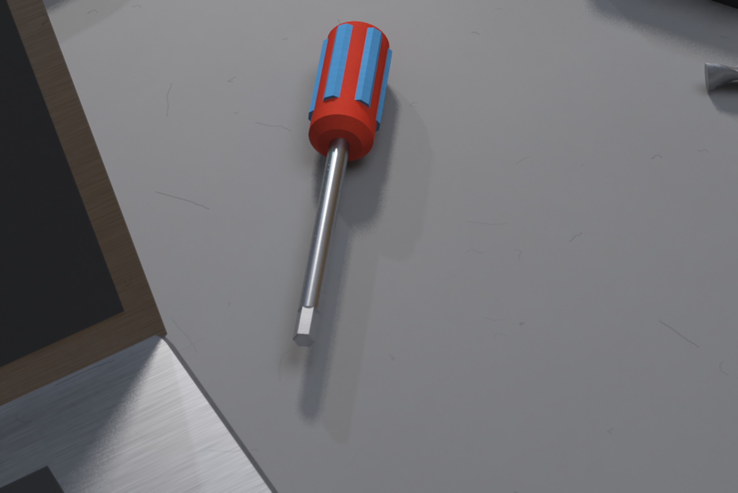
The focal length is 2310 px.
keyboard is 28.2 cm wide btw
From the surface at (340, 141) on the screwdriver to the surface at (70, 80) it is 9.7 cm.
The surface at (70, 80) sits 60.5 cm from the camera.
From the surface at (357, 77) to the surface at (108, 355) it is 11.9 cm.
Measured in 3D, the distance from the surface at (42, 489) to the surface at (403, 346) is 10.9 cm.
